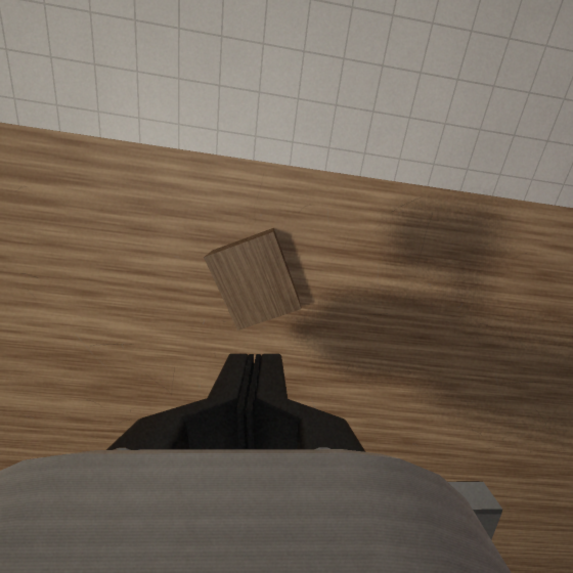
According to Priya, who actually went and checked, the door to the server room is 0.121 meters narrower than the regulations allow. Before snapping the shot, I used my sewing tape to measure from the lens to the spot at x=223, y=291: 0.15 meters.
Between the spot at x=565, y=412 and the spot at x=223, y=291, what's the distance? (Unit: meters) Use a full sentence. A string stretched from the spot at x=565, y=412 to the spot at x=223, y=291 would measure 0.291 meters.
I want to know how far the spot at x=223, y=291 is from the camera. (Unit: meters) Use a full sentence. The depth of the spot at x=223, y=291 is 0.15 meters.
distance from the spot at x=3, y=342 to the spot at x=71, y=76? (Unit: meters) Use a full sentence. Going straight from the spot at x=3, y=342 to the spot at x=71, y=76 covers 0.172 meters.
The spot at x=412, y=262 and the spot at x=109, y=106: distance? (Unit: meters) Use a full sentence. As the crow flies, the spot at x=412, y=262 to the spot at x=109, y=106 is 0.193 meters.
